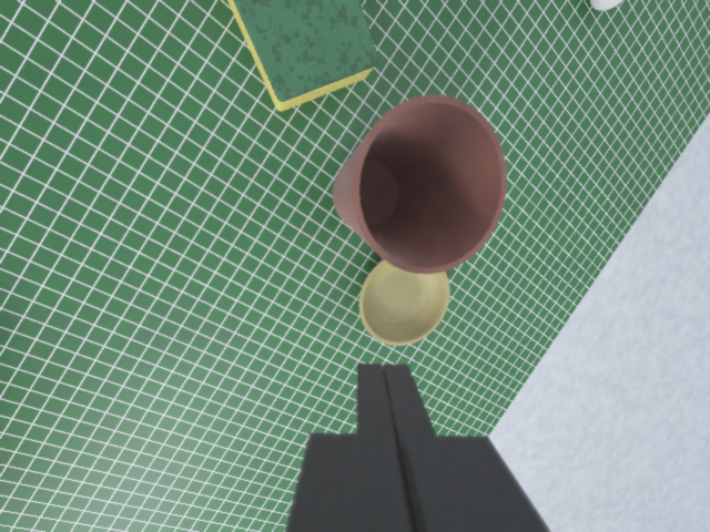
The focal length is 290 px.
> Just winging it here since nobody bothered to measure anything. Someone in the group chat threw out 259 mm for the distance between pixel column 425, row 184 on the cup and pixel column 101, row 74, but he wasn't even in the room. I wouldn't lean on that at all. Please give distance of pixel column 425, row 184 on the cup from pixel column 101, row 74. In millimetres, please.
~196 millimeters
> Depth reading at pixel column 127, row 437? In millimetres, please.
Estimated at 207 millimeters.
